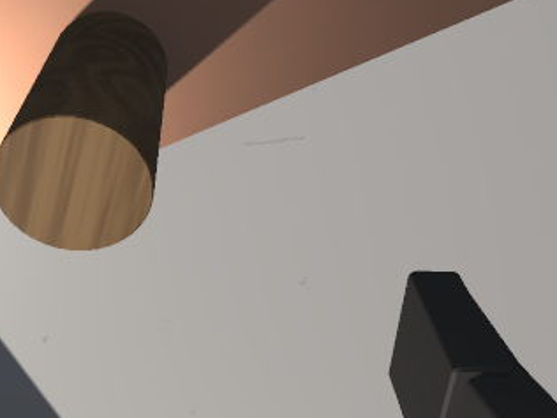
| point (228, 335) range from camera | 11.2 inches |
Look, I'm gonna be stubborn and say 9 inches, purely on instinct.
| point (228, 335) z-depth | 11.2 inches |
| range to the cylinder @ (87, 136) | 5.6 inches |
